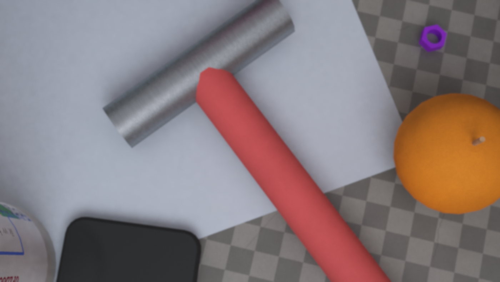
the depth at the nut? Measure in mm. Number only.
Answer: 358
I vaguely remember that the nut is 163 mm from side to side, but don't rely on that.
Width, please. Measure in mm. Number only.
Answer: 14
